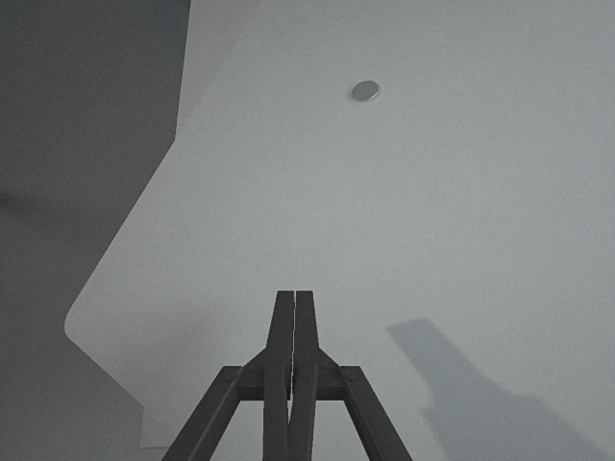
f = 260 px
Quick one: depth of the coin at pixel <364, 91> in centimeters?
21.1 centimetres

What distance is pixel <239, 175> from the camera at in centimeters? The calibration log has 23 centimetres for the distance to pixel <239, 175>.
23 centimetres

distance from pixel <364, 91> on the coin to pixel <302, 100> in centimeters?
5.8 centimetres

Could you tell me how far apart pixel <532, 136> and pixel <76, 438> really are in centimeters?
162.6 centimetres

